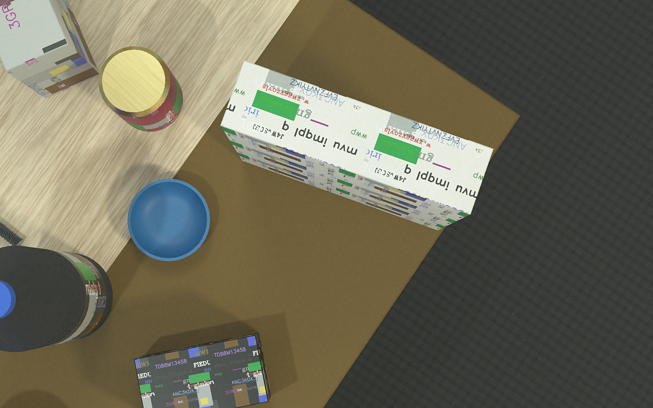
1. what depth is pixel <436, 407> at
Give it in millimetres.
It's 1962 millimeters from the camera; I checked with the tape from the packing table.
1962 mm
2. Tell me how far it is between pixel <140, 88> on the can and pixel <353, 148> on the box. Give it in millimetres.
about 267 mm
